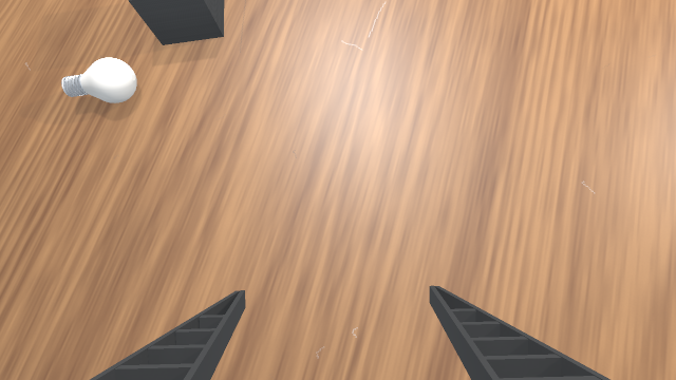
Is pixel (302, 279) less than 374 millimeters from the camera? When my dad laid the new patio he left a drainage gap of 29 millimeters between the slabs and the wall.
yes

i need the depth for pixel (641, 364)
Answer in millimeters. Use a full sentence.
The z-distance from the camera to pixel (641, 364) is 211 millimeters.

